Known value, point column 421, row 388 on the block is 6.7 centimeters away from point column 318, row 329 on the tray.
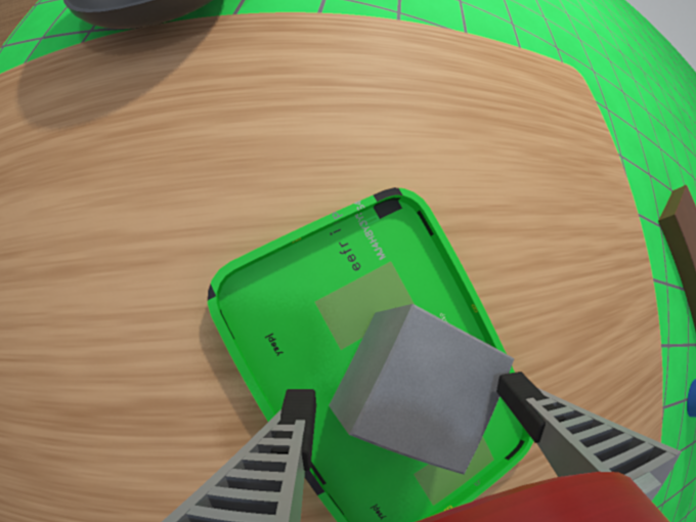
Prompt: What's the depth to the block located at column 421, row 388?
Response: 11.7 centimeters.

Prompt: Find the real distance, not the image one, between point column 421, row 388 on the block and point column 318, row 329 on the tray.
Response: It comes to 6.7 centimeters.

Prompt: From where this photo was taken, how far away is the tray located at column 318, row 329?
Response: 16.7 centimeters from the camera.

